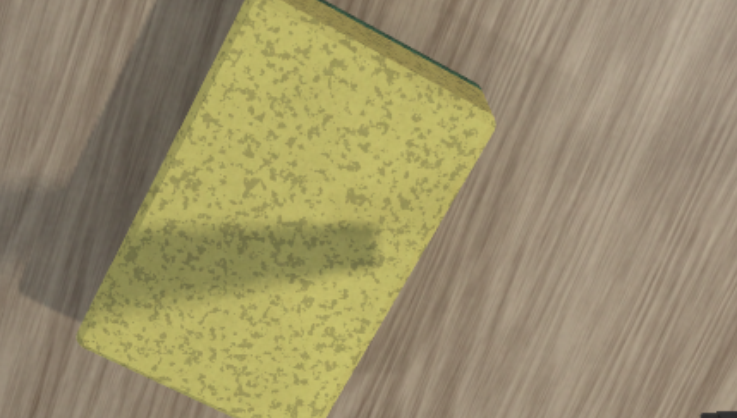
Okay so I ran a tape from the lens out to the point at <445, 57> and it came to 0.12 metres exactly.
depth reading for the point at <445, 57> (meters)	0.12
